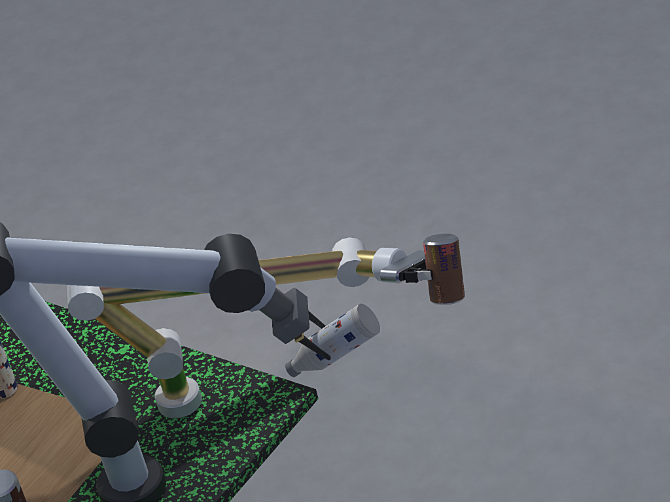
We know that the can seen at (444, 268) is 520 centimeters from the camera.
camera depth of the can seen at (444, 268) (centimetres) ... 520
